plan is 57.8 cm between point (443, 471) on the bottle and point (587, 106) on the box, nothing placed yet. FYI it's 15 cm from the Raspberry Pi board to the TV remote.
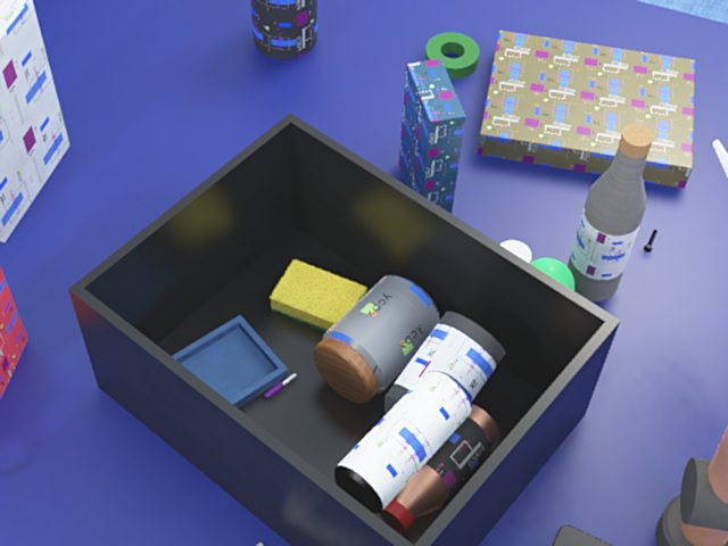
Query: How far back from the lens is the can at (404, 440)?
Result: 93.9 cm
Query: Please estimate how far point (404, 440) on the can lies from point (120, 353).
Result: 28 cm
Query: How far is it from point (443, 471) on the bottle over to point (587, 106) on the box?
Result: 54.2 cm
